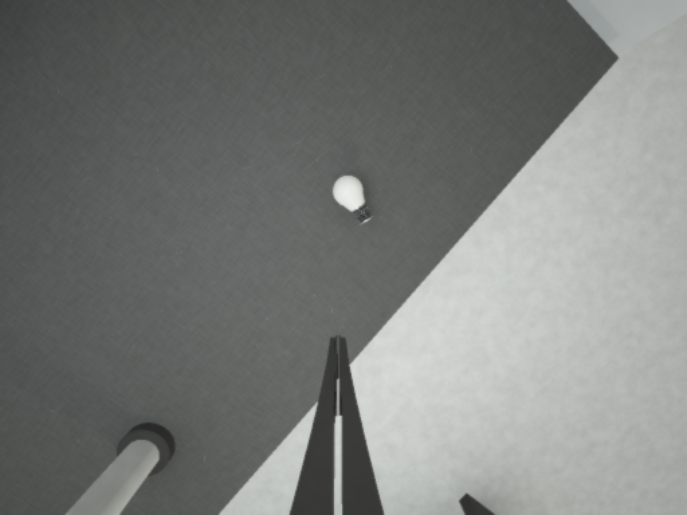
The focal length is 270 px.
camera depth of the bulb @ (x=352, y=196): 40.1 centimeters
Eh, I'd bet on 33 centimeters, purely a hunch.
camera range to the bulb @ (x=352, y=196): 40.1 centimeters
